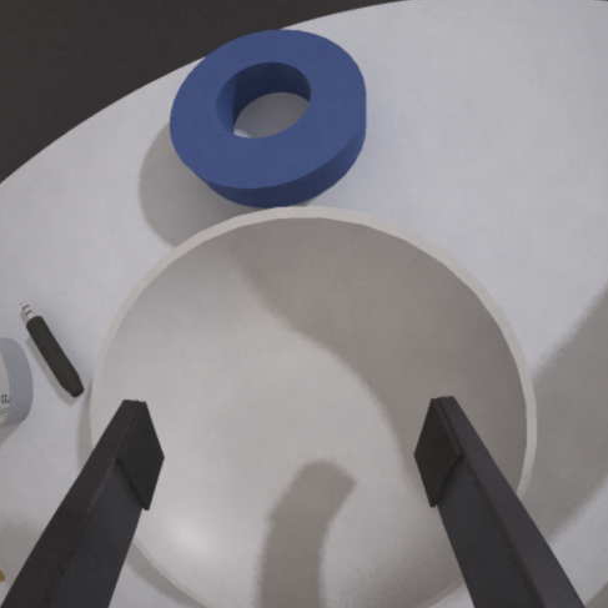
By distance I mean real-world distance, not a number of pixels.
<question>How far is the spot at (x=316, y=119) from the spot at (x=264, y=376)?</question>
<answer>approximately 3.2 inches</answer>
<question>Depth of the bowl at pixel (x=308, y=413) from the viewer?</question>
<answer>approximately 4.4 inches</answer>
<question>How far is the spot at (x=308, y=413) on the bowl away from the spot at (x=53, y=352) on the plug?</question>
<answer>approximately 4.2 inches</answer>
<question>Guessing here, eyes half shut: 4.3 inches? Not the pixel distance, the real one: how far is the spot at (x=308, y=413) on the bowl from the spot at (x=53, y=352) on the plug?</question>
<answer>approximately 4.2 inches</answer>
